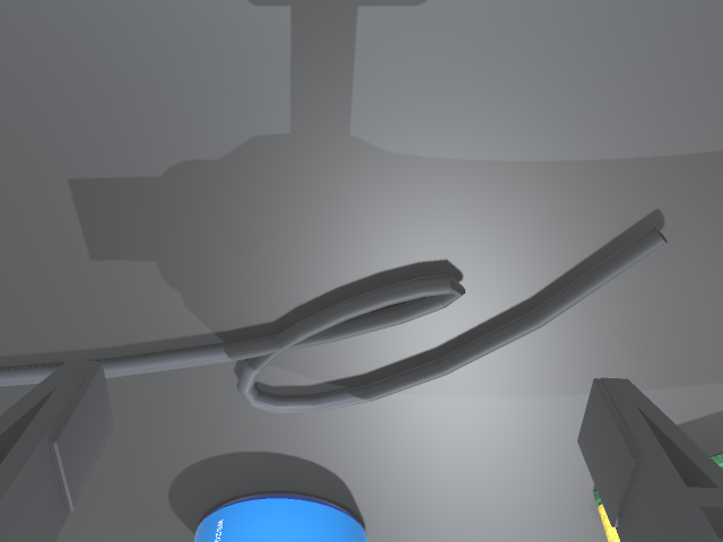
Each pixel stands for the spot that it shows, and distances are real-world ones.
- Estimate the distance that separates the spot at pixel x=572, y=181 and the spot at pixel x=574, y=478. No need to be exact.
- About 16 centimeters, straight-line.
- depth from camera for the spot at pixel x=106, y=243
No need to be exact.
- The camera is 20 centimeters from the spot at pixel x=106, y=243.
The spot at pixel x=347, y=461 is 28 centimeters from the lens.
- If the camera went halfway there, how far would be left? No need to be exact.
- That comes to 14 centimeters.
